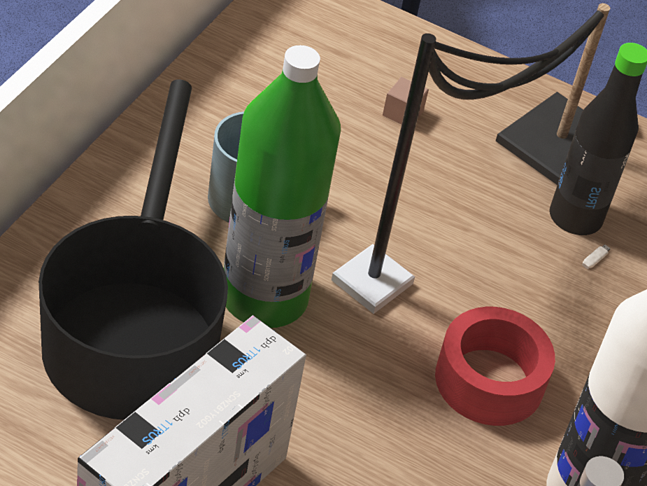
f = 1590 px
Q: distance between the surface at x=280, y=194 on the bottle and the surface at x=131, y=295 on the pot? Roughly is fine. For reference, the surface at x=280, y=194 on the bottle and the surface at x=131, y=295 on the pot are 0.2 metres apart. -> 0.2 metres
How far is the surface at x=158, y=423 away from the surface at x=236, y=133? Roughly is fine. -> 0.4 metres
